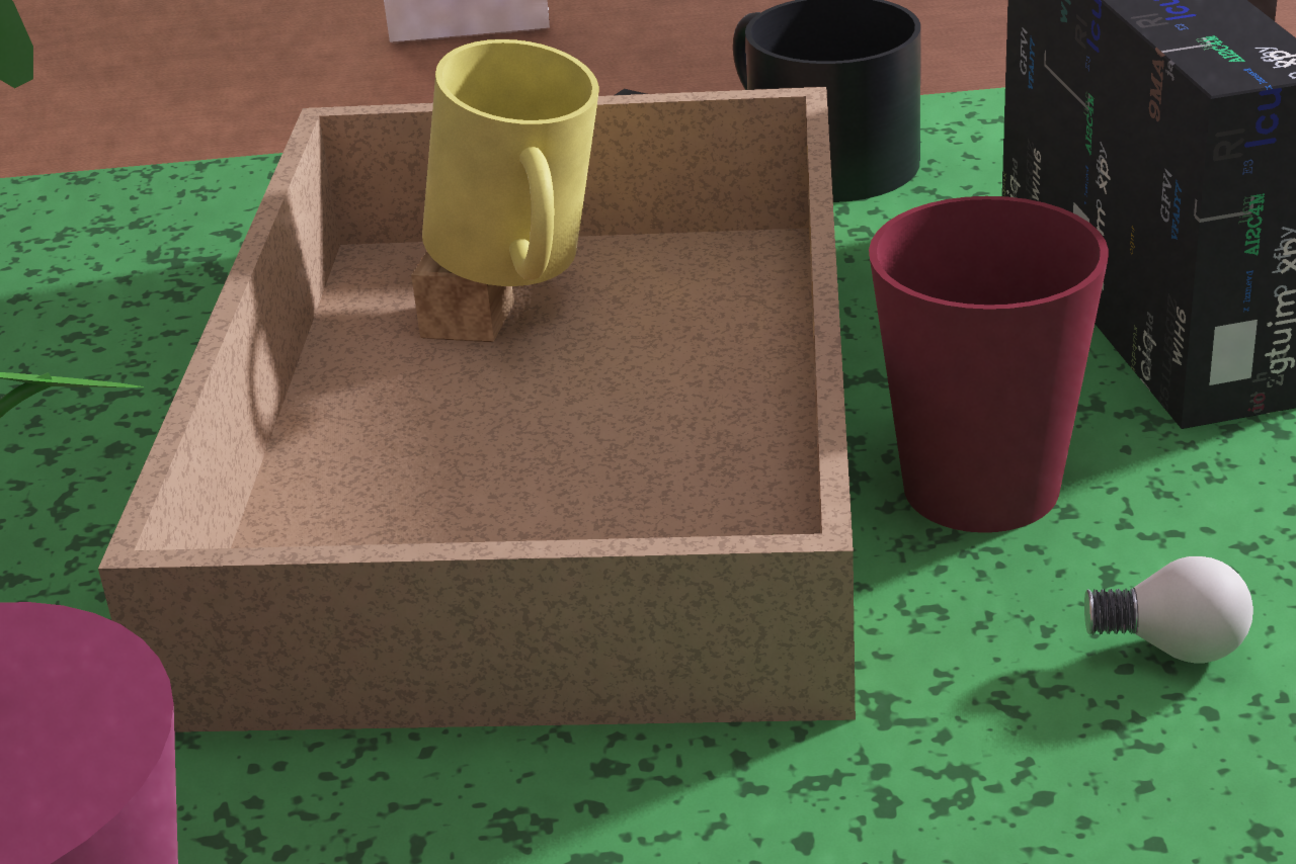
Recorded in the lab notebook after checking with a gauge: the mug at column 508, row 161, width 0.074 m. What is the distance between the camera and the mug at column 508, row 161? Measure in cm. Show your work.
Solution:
Actual size = 7.4 cm (as stated)
Edge pixels: (428, 155), (587, 170)
Size in the image = √((587 − 428)² + (170 − 155)²) = 160 px
Focal length ≈ 2080 px
Distance from the camera = focal length × actual size / size in the image = 2080 × 7.4 / 160 = 96.2 cm
